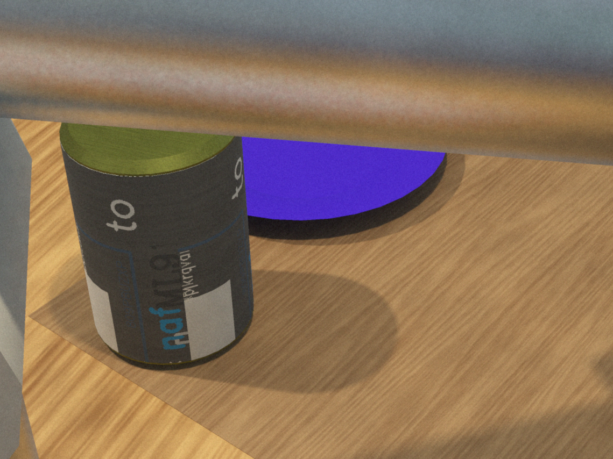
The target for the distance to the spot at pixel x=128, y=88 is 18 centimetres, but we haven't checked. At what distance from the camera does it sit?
~24.1 centimetres
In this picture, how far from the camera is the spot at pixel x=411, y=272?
~54.2 centimetres
